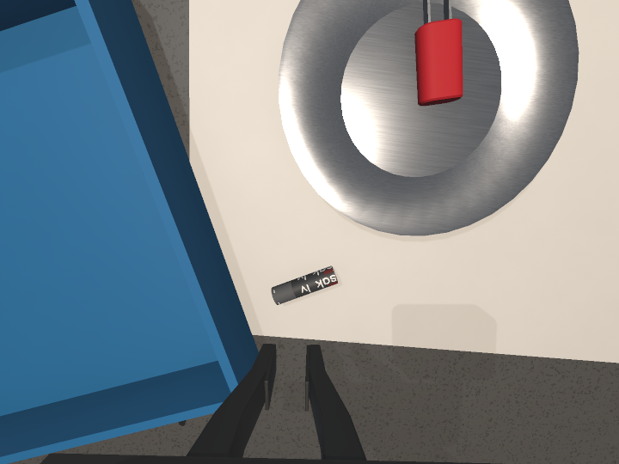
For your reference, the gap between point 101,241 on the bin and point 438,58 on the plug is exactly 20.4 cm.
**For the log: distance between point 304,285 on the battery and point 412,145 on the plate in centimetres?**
Straight line: 9.8 centimeters.

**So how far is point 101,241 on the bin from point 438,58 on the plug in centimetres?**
It comes to 20.4 centimeters.

